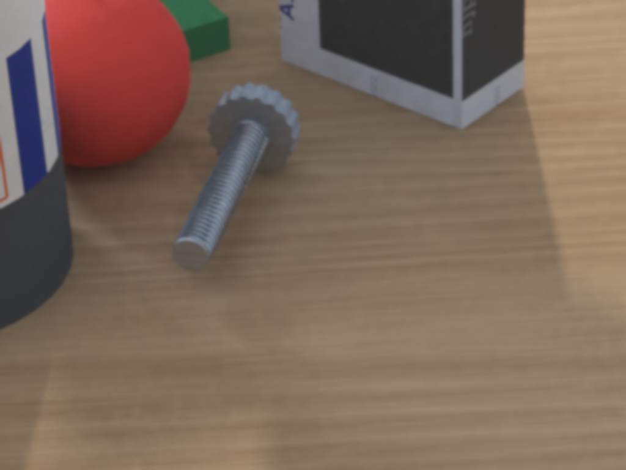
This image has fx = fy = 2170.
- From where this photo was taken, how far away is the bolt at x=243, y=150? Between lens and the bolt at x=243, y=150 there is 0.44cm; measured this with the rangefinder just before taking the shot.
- I think there's been a mix-up: it looks like 67.4cm, not 0.44cm.
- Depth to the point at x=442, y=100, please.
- 71.4cm.
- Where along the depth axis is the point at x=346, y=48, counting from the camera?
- 73.4cm.
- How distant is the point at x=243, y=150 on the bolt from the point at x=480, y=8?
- 9.2cm.
